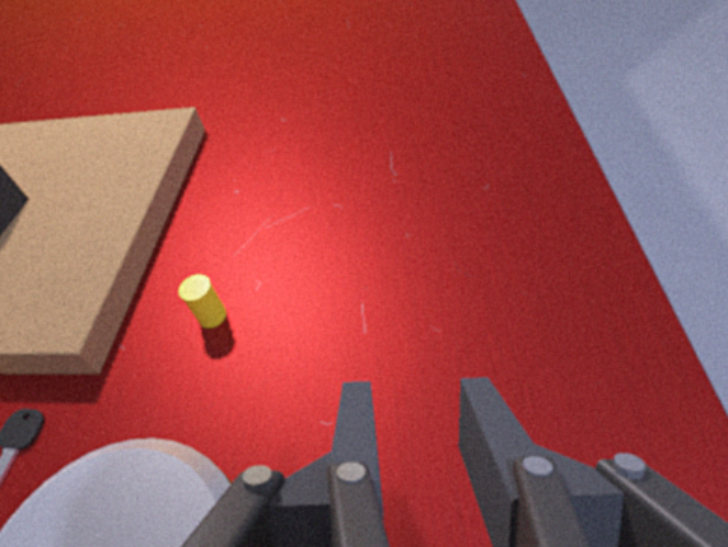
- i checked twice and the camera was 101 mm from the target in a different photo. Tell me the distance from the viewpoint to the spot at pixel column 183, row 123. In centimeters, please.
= 40.8
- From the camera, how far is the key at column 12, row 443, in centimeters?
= 28.2
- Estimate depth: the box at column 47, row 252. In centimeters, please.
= 34.1
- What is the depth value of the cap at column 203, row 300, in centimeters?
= 29.5
